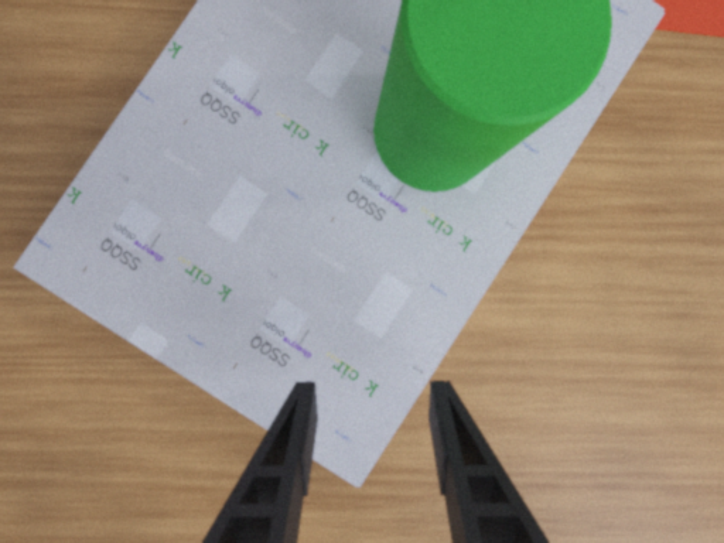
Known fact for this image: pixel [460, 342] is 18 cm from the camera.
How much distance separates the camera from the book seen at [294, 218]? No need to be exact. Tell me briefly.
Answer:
16 cm from the camera.
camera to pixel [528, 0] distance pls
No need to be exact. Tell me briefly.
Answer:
9 cm.
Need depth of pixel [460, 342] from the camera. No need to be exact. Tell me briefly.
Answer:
I'll go with the given 18 cm.
